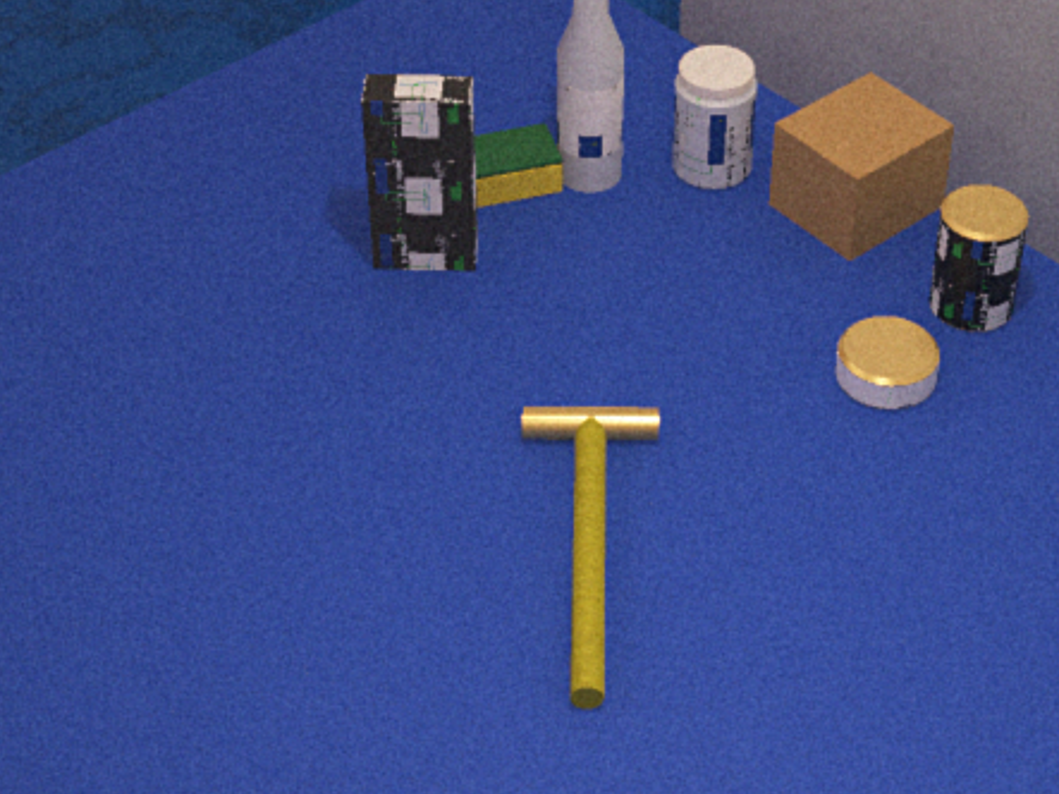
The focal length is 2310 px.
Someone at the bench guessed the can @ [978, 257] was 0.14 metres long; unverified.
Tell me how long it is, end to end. 0.13 metres
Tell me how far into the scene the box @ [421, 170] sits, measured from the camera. 1.97 metres
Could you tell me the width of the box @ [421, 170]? 0.09 metres
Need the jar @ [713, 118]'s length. 0.13 metres
